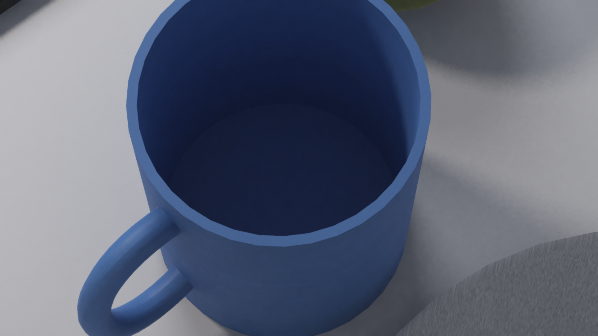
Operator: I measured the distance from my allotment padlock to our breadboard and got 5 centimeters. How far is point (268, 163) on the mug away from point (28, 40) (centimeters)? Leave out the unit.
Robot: 9.7
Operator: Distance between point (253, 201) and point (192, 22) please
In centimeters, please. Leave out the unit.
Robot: 9.7
